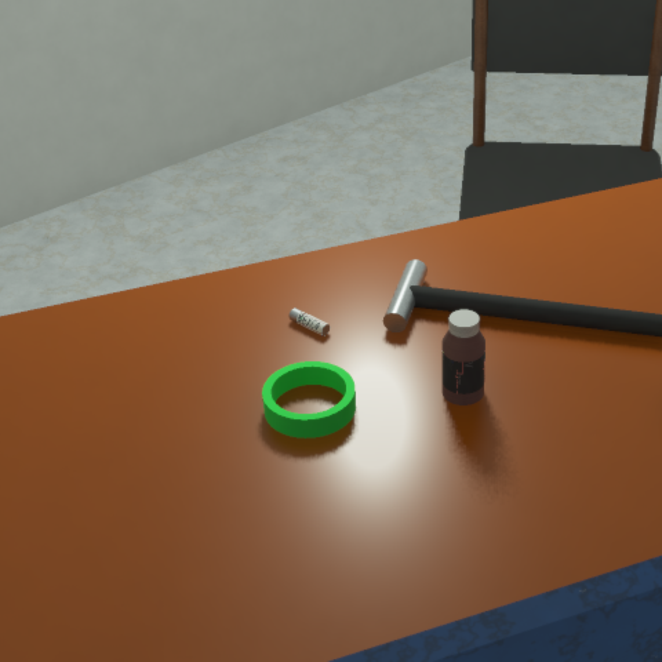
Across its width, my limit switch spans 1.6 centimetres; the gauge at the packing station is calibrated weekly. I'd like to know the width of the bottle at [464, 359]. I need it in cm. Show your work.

Depth ≈ 119.1 cm
Opposite edges: (443, 357), (484, 357)
Size in the image = 484 - 443 = 41 px
Focal length ≈ 1190 px
True size = depth · size in the image / focal length = 119.1 · 41 / 1190 = 4.1 cm
